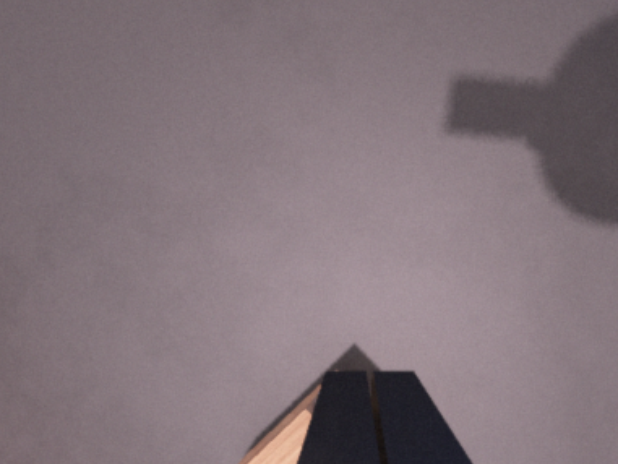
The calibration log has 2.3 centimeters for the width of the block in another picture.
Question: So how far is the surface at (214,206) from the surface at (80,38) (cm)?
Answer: 7.9 cm

